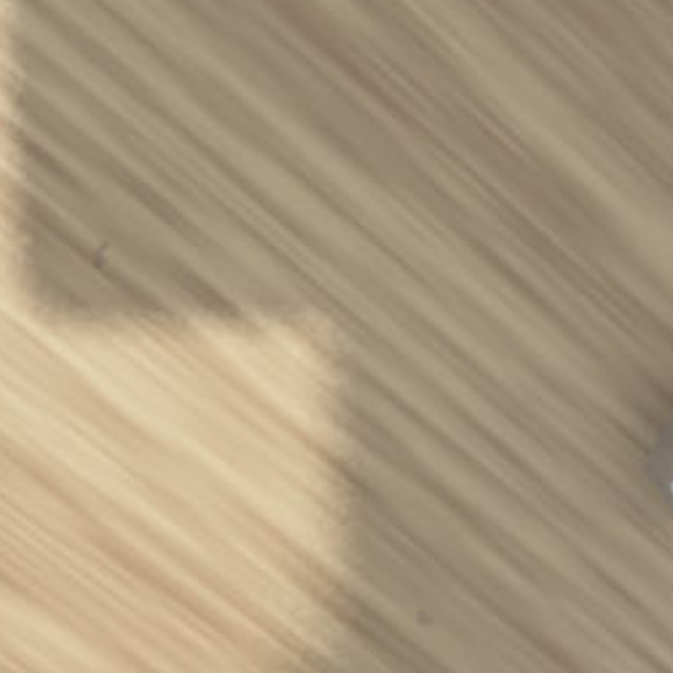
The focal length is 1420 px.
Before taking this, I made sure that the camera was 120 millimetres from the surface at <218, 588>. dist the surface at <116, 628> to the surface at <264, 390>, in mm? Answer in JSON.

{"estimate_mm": 24}

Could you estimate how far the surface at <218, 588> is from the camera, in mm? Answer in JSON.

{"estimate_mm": 120}

